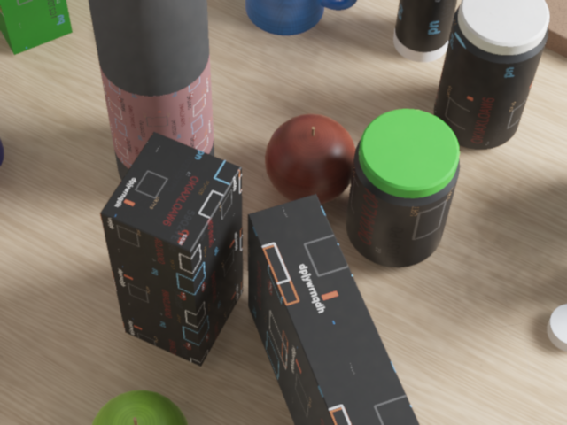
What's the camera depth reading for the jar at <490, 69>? Approx. 38.1 inches
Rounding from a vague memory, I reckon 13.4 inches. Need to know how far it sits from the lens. Approx. 38.1 inches
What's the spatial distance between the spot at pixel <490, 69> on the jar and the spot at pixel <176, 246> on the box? Approx. 13 inches
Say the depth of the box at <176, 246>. Approx. 31.2 inches
